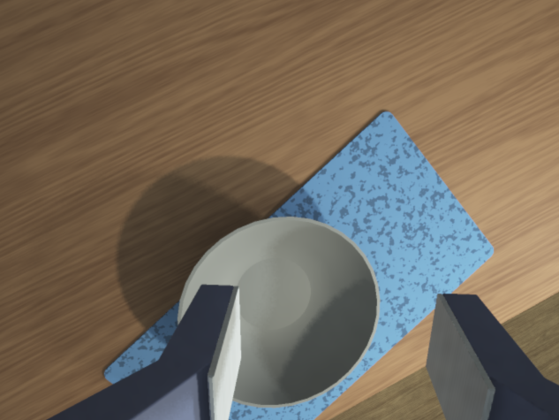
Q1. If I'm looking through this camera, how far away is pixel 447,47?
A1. The range from the camera to pixel 447,47 is 0.422 m.

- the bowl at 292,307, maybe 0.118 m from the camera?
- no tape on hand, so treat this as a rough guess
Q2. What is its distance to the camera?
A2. The camera sees the bowl at 292,307 at a depth of 0.443 m.

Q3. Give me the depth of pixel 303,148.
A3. Relative to the camera, pixel 303,148 sits at a depth of 0.416 m.

